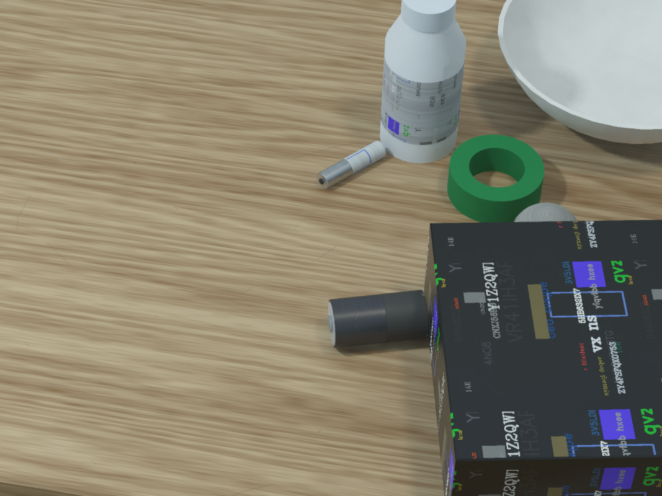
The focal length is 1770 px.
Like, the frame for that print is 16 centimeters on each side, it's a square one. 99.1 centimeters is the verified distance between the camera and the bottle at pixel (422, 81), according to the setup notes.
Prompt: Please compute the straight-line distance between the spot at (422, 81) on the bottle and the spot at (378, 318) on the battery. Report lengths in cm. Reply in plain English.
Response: The segment joining the spot at (422, 81) on the bottle and the spot at (378, 318) on the battery has a length of 14.8 centimeters.

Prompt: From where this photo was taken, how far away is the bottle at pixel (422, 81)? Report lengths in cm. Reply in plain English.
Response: Relative to the camera, the bottle at pixel (422, 81) sits at a depth of 99.1 centimeters.

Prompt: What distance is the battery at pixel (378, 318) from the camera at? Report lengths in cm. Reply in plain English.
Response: Relative to the camera, the battery at pixel (378, 318) sits at a depth of 92.6 centimeters.

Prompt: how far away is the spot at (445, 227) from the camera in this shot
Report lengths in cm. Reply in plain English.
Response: The distance from the camera to the spot at (445, 227) is 92.7 centimeters.

